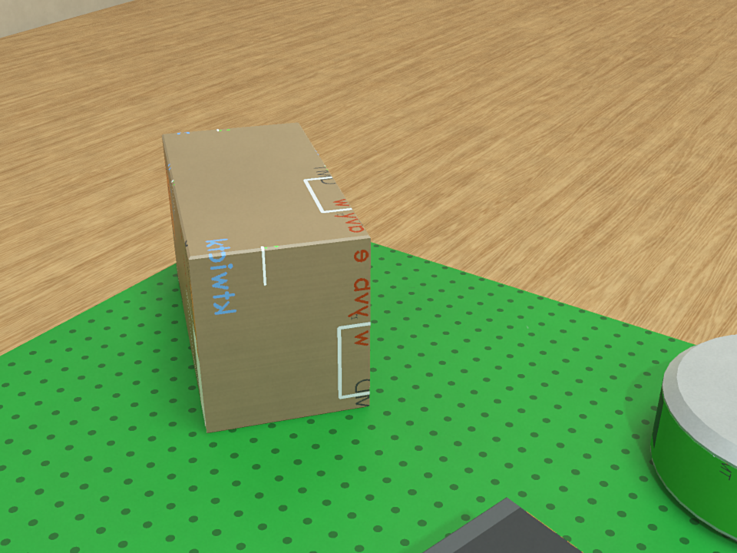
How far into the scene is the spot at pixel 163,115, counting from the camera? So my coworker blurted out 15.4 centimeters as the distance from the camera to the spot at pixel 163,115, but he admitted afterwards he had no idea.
Roughly 258.1 centimeters.

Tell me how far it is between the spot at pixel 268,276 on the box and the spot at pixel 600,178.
The distance is about 198.7 centimeters.

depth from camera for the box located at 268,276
The box located at 268,276 sits about 30.4 centimeters away.

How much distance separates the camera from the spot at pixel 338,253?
Roughly 30.8 centimeters from the viewpoint.

